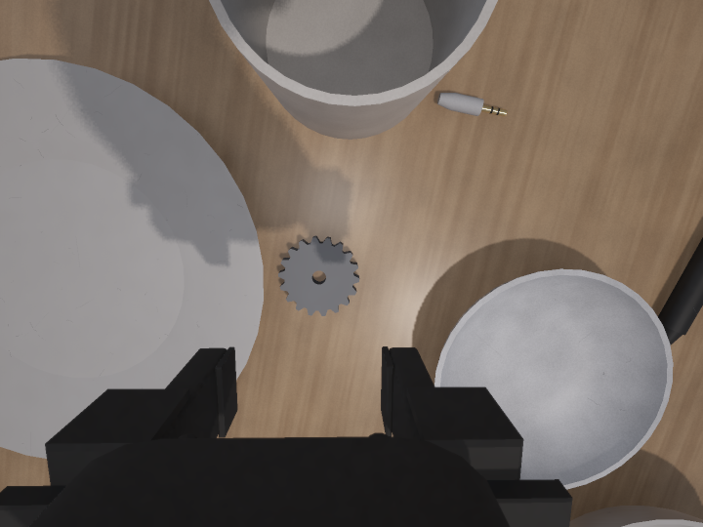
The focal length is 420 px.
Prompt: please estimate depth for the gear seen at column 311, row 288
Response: Roughly 22.6 centimeters.

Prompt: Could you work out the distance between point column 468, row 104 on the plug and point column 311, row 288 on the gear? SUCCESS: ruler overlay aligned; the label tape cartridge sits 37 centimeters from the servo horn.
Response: About 12.4 centimeters apart.

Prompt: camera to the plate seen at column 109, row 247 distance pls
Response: Roughly 22.4 centimeters from the viewpoint.

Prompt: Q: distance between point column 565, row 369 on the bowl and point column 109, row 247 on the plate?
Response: Looks like 26.4 centimeters.

